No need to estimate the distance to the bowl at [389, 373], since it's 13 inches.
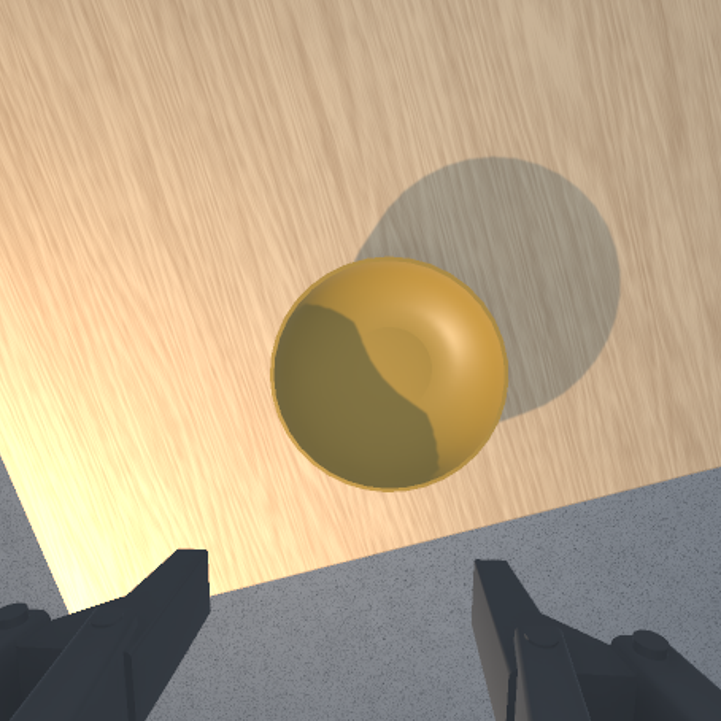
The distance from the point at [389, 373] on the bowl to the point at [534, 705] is 11 inches.
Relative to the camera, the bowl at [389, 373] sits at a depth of 13 inches.
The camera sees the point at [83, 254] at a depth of 13 inches.
